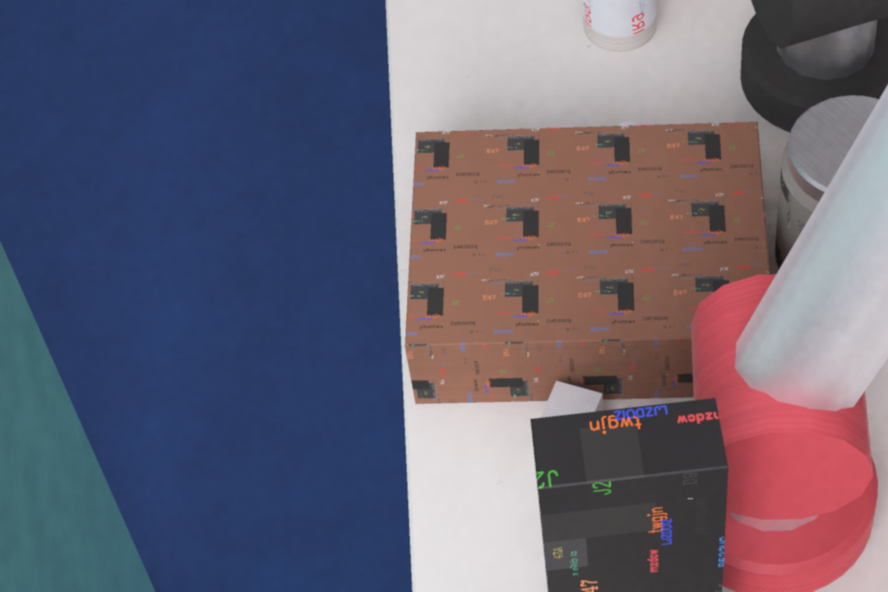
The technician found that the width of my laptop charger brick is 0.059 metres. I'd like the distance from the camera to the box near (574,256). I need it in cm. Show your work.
True size ≈ 20.7 cm
Edge pixels: (409, 269), (768, 258)
Apparent size = √((768 - 409)² + (269 - 258)²) = 359 px
Focal length ≈ 2010 px
Distance = focal length · true size / apparent size = 2010 · 20.7 / 359 = 115.9 cm
